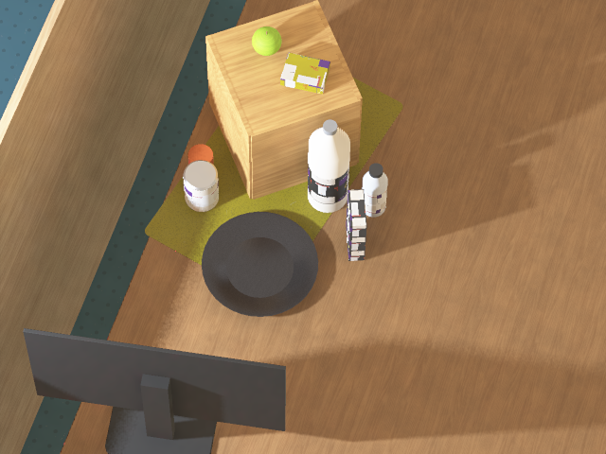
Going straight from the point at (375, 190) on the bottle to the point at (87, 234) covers 1.04m.
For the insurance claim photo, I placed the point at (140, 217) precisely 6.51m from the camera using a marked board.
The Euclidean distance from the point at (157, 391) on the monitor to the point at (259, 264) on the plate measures 0.52m.
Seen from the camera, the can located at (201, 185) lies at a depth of 5.45m.
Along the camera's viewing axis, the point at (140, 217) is 6.51m out.
